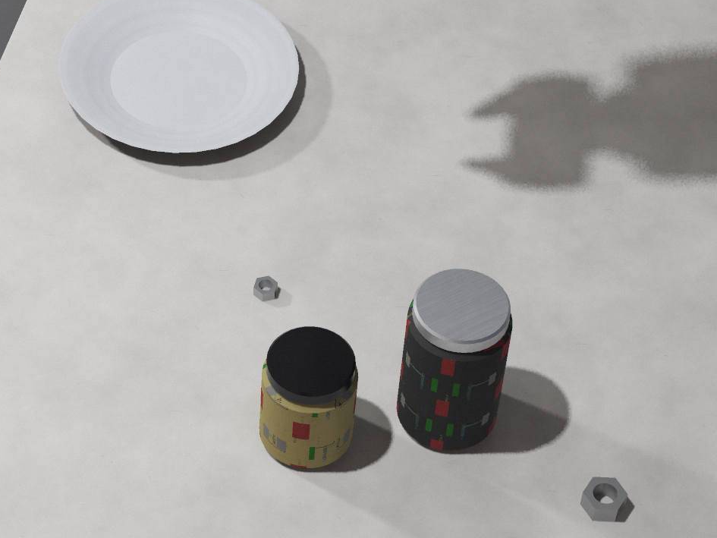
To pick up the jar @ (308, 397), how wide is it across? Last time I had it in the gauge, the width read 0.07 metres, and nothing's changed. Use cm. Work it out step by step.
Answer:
True span ≈ 7.0 cm, as given
There's nothing to calculate: the width is 7.0 cm.
